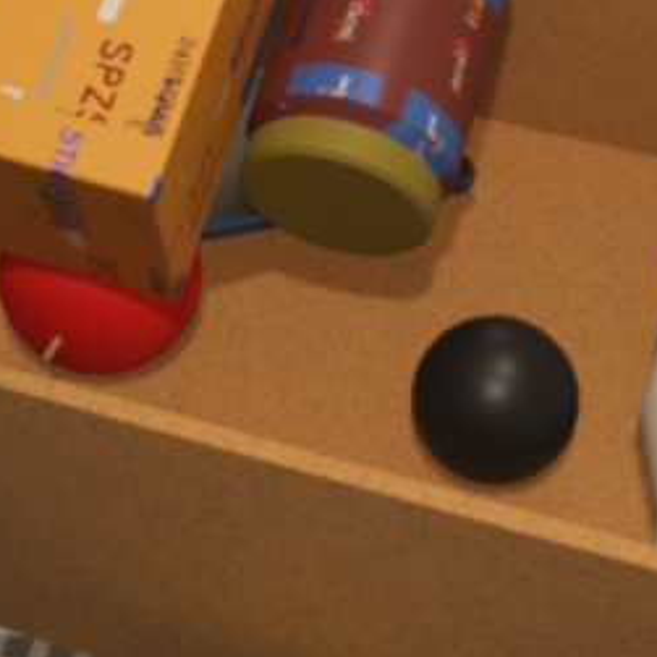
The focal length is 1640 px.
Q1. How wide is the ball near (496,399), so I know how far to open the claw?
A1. 5.5cm

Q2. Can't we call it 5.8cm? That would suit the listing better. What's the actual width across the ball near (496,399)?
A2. 5.5cm

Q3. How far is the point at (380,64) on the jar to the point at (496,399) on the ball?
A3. 11.3cm

